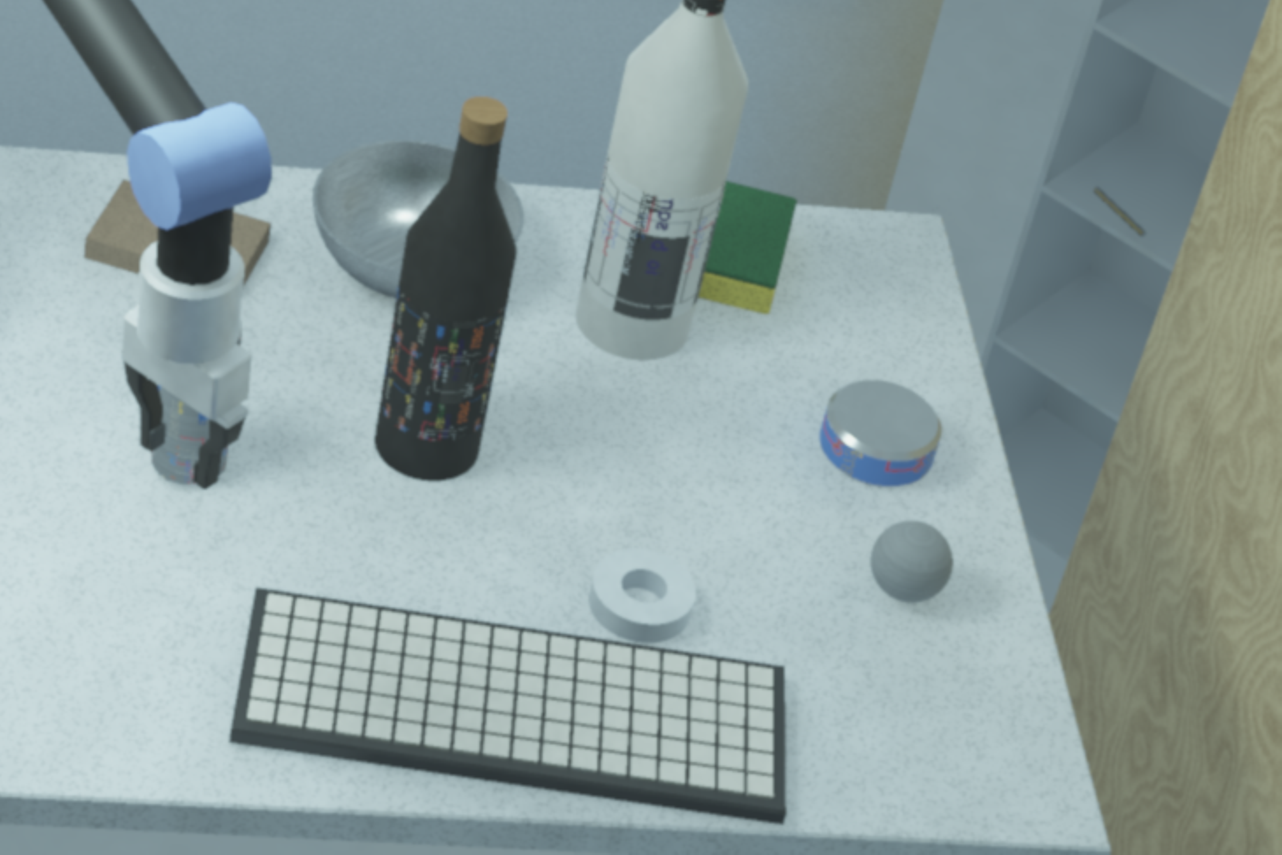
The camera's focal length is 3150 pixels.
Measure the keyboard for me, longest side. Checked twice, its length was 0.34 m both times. 0.34 m, going by the figure you gave.
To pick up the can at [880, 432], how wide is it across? 0.08 m
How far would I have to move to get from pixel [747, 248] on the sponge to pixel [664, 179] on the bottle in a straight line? Straight line: 0.19 m.
